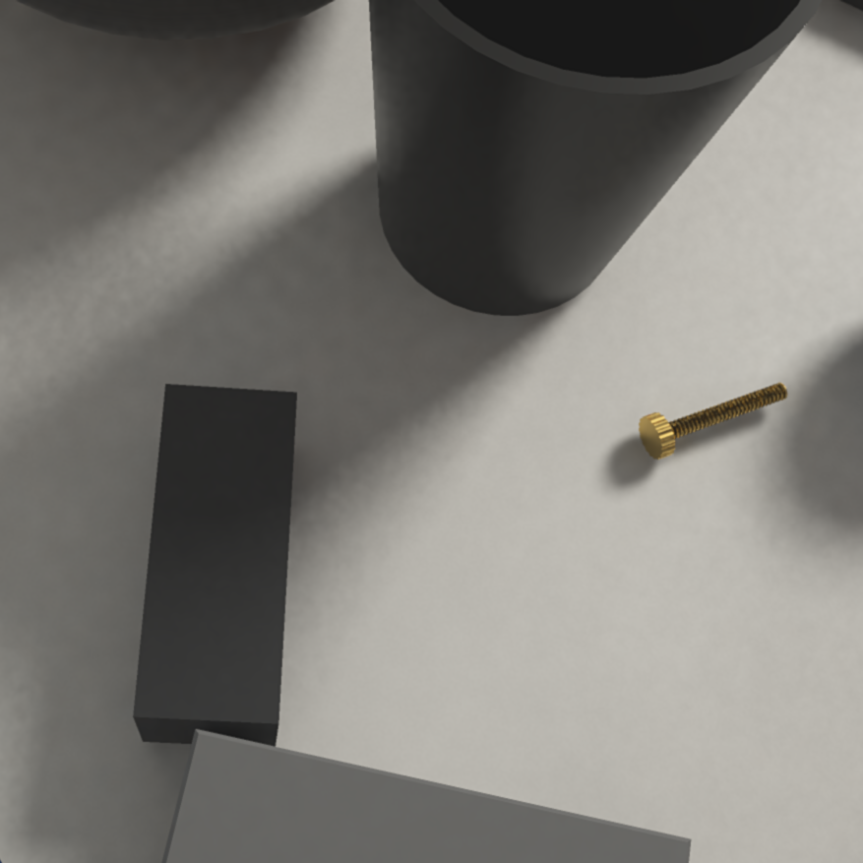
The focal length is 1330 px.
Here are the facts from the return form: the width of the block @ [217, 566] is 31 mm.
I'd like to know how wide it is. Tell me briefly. 31 mm
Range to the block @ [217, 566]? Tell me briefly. 297 mm.
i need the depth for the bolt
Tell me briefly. 341 mm from the camera.
